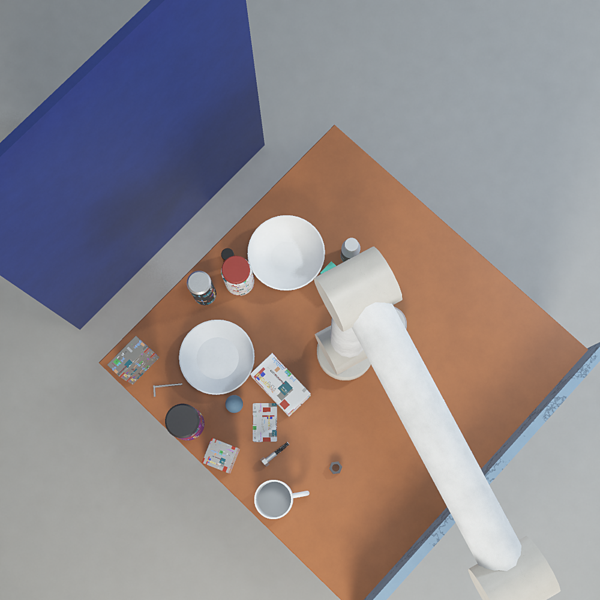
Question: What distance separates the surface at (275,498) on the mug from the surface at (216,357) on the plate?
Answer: 0.34 m.

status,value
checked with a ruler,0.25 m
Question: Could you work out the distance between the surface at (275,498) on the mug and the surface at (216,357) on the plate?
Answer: 0.25 m.

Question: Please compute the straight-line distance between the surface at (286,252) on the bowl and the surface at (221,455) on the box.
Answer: 0.36 m.

